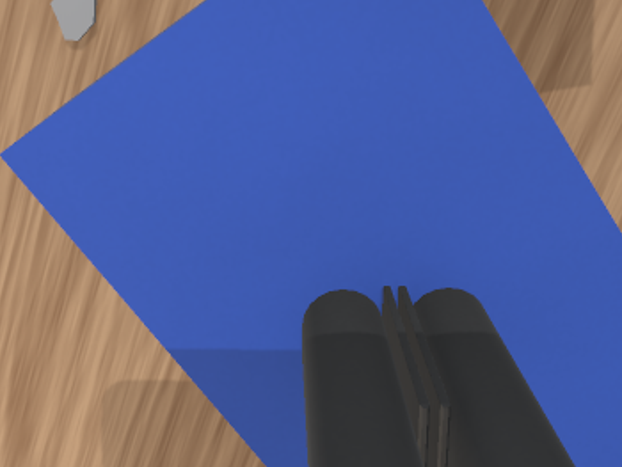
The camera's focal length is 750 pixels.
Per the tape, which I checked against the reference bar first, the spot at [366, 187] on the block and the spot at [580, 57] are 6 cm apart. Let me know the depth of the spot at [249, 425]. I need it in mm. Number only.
108
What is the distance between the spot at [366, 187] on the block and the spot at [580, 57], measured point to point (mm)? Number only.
60
